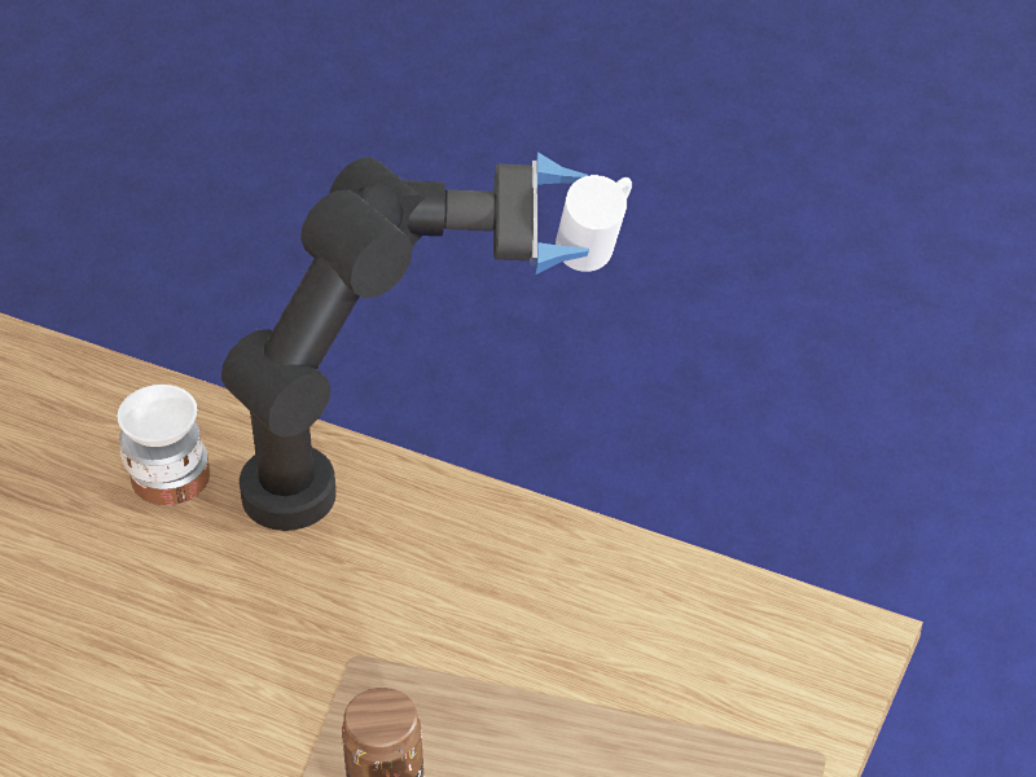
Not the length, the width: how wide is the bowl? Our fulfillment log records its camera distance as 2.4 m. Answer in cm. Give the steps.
Distance = 240.0 cm (your figure)
Opposite edges: (118, 415), (196, 415)
Size in pixels = 196 − 118 = 78 px
Focal length ≈ 2270 px
Real size = distance × size in pixels ÷ focal length = 240.0 × 78 ÷ 2270 = 8.2 cm
